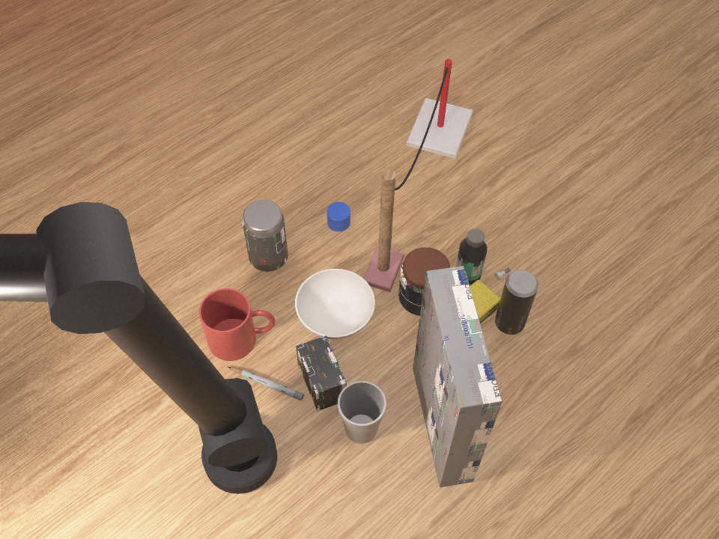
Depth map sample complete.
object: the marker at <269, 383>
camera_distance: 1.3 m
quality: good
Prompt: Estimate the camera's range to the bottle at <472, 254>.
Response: ~1.35 m.

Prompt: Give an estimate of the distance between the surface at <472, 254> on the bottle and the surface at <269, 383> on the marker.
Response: ~0.38 m.

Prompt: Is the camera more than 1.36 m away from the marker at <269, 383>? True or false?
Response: False.

